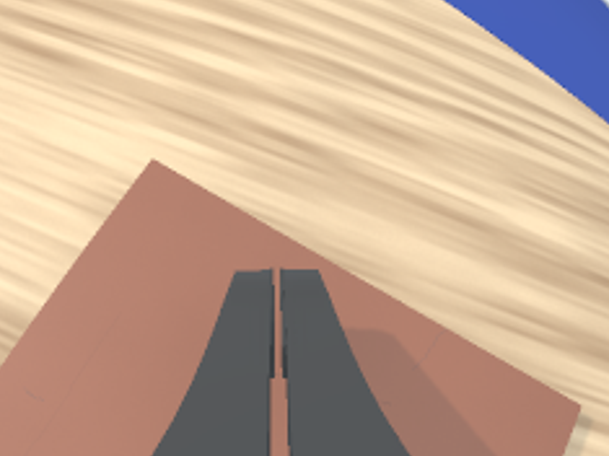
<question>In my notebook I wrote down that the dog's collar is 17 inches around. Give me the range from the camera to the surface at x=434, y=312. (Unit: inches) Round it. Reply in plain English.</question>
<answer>About 5 inches from the camera.</answer>
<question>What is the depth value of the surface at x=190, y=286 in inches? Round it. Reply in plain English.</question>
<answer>The depth is 5 inches.</answer>
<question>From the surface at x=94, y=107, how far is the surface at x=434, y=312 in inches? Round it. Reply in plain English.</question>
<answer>About 4 inches apart.</answer>
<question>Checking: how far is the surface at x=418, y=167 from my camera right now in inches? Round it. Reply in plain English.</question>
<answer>Close to 6 inches.</answer>
